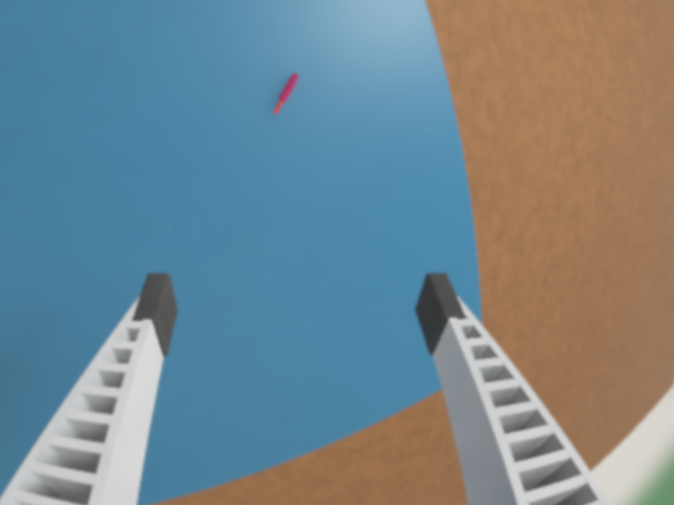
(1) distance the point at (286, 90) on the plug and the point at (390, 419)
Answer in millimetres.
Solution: 1786 millimeters
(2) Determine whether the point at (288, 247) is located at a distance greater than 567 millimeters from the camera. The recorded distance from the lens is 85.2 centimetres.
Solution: yes
